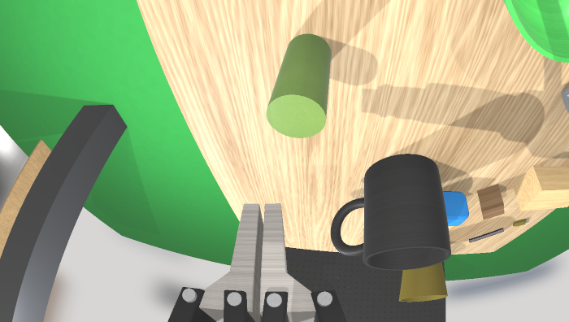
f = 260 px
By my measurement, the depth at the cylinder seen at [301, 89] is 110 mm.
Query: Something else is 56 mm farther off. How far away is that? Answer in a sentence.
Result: That comes to 166 mm.
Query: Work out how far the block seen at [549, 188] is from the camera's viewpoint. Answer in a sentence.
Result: It's 168 mm away.
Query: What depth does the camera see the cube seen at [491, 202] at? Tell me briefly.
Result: 220 mm.
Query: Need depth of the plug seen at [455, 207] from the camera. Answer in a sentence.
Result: That's 233 mm.
